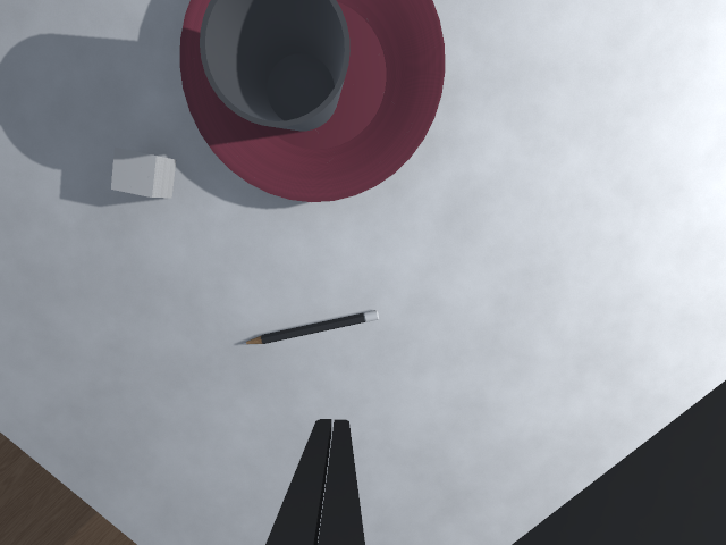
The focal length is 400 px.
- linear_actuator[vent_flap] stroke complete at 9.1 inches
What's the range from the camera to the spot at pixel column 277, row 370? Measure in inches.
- 13.7 inches
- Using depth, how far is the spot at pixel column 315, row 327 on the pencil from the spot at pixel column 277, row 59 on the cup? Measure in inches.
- 8.2 inches
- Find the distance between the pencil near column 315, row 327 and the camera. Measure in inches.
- 13.1 inches
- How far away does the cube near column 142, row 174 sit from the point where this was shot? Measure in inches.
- 11.4 inches
